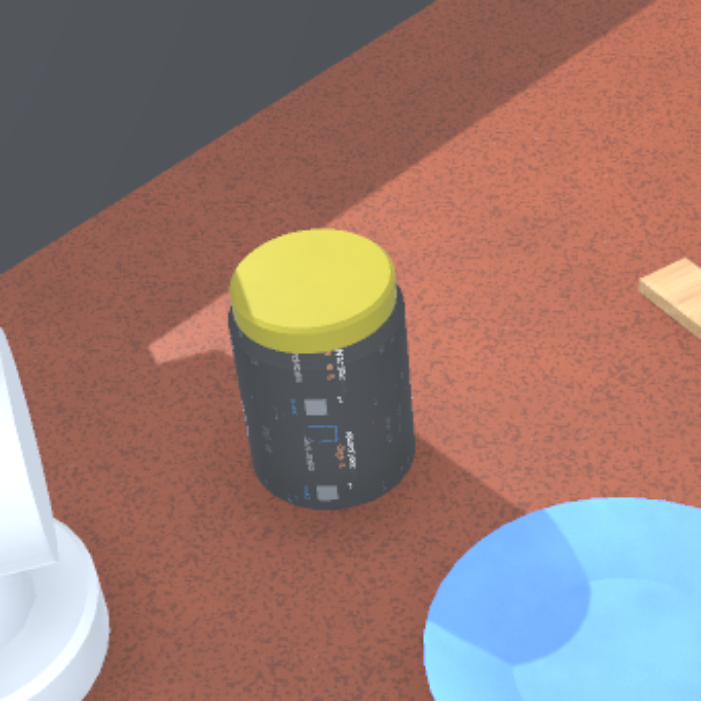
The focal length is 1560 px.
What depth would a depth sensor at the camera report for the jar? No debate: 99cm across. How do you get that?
99cm can't be right, so I'll go by the picture.
True span ≈ 7.7 cm
Edges: (237, 377), (407, 361)
Apparent span = √((407 - 237)² + (377 - 361)²) = 171 px
Distance = focal length × true span / apparent span = 1560 × 7.7 / 171 = 70.2 cm
